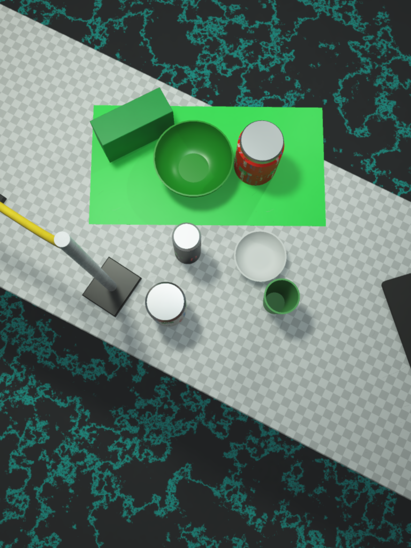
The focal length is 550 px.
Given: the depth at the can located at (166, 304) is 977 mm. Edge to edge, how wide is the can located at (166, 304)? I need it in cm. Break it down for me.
Distance ≈ 97.7 cm (from the question)
Edges: (148, 313), (185, 295)
Span in pixels = √((185 - 148)² + (313 - 295)²) = 41 px
True span = distance × span in pixels / focal length = 97.7 × 41 / 550 = 7.3 cm
